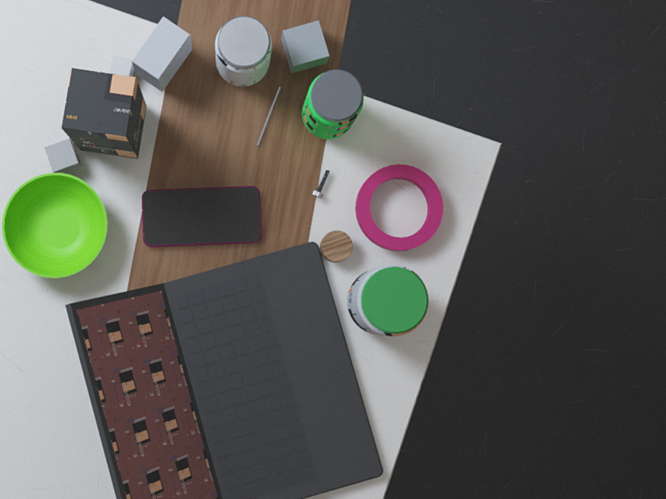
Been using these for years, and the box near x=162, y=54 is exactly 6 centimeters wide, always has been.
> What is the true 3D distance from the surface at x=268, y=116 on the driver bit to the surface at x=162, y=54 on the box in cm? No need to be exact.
It comes to 13 centimeters.
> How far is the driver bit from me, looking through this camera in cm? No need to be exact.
The camera is 127 centimeters from the driver bit.
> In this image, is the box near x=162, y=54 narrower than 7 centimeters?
Yes
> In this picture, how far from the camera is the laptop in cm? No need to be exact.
124 centimeters.
